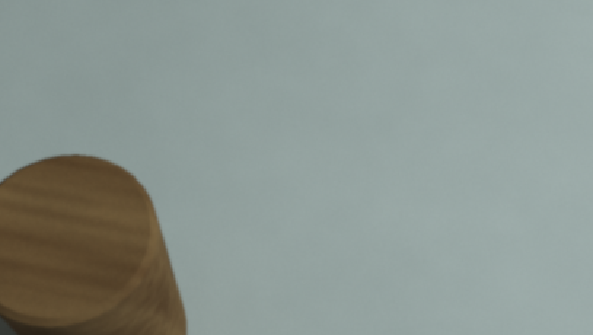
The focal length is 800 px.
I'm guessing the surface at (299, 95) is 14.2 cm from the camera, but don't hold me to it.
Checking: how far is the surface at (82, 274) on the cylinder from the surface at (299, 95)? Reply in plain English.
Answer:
They're about 11.5 cm apart.
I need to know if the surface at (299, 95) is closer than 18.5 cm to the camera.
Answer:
No
